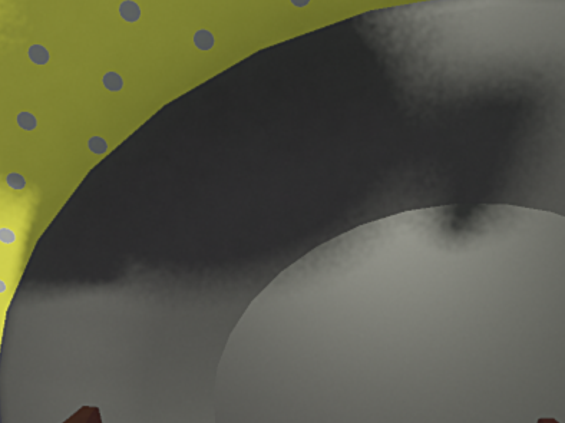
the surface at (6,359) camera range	6 inches
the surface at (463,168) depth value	5 inches
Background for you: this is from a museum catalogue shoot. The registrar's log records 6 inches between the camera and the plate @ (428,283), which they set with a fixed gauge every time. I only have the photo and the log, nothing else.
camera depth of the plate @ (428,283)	6 inches
